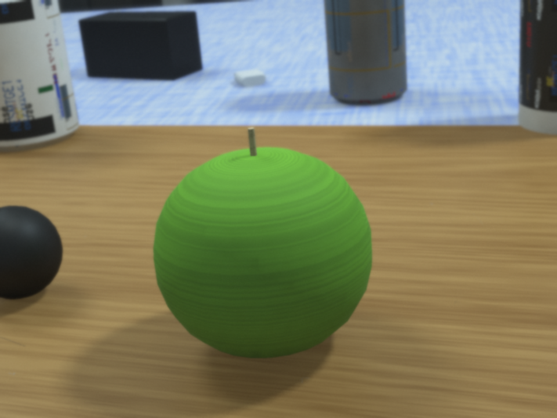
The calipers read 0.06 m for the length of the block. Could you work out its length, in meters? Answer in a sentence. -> It's 0.06 m long.
